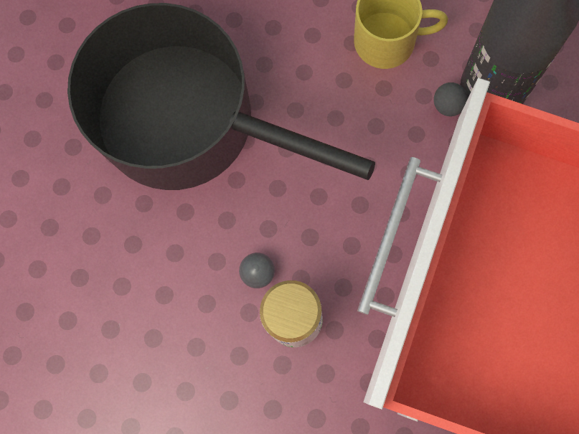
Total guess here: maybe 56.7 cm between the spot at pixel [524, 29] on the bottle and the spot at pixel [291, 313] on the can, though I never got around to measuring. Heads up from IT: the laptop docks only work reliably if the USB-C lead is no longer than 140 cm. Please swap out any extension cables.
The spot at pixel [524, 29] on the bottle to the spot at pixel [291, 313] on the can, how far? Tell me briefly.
Estimated: 37.9 cm.
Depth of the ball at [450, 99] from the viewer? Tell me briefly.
About 100 cm.
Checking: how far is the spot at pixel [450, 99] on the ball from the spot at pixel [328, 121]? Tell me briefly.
About 15.7 cm.
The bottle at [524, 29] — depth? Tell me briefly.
Approximately 79.9 cm.
